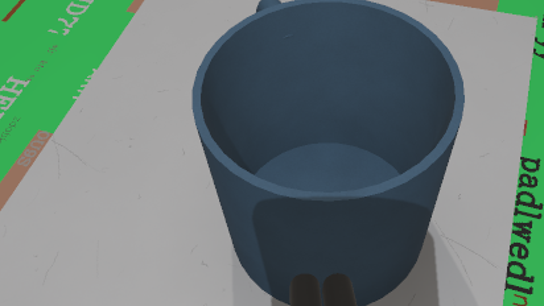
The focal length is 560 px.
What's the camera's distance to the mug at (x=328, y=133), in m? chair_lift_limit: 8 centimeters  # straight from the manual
0.283

